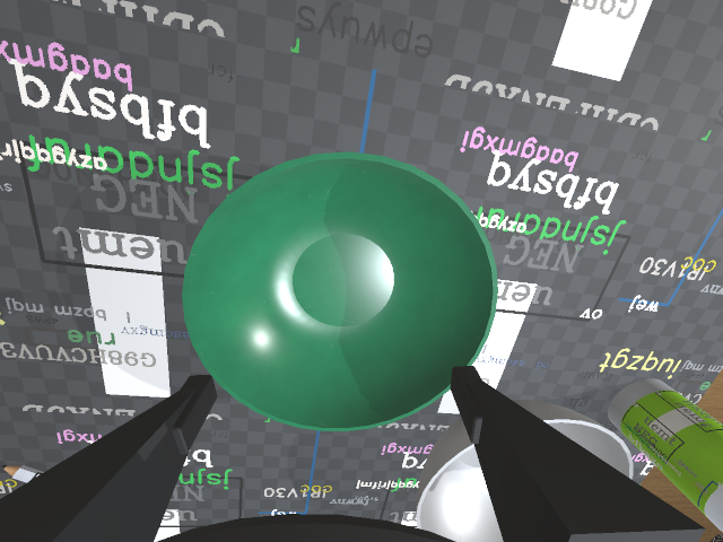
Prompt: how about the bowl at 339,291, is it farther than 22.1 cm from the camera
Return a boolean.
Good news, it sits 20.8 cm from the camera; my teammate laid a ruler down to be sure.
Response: false

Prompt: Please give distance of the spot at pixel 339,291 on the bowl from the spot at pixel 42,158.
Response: roughly 17.6 cm

